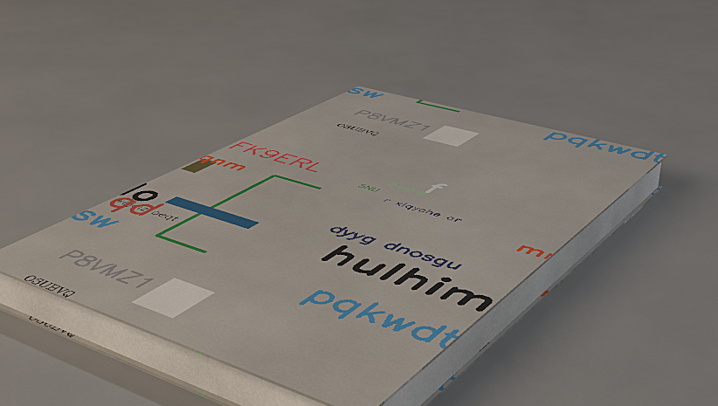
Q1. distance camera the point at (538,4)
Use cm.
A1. ~78cm

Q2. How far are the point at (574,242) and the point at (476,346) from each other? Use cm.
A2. ~8cm

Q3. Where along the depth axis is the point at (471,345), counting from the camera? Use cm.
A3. ~35cm

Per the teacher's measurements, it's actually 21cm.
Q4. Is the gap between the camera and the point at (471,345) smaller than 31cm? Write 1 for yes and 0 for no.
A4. 1

